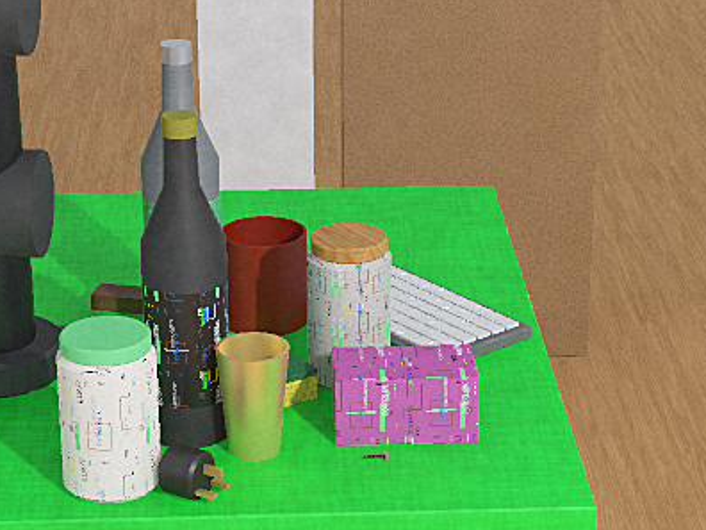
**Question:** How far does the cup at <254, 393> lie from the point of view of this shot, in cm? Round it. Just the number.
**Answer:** 193

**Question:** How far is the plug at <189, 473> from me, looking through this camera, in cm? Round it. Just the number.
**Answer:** 187

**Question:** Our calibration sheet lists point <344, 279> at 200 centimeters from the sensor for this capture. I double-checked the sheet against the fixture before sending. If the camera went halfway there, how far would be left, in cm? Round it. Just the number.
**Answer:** 100

